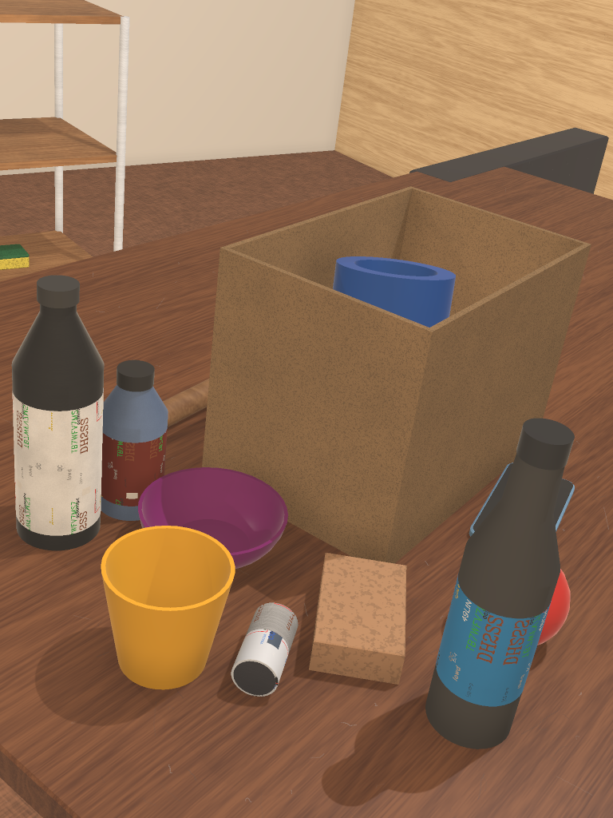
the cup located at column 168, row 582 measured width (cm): 7.8
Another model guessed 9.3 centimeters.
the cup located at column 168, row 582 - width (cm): 7.8
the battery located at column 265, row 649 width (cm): 3.1
